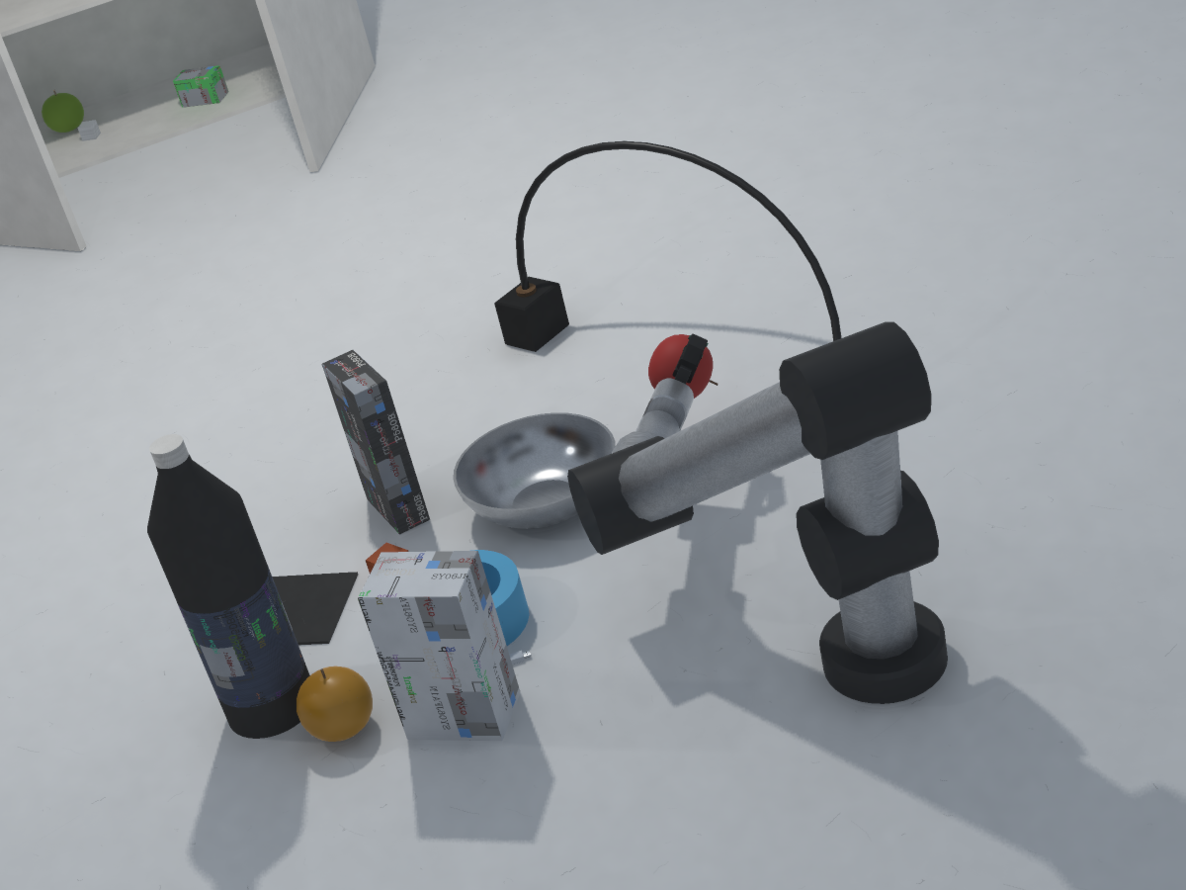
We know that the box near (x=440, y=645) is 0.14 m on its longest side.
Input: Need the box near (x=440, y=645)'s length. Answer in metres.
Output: 0.14 m end to end.
